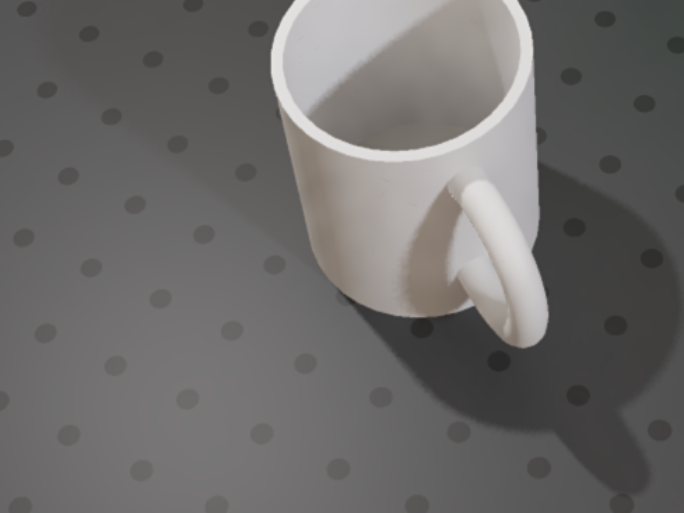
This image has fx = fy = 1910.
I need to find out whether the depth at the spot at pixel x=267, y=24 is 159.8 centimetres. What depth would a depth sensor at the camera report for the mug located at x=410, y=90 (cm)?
54.9
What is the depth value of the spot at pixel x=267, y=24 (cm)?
59.4
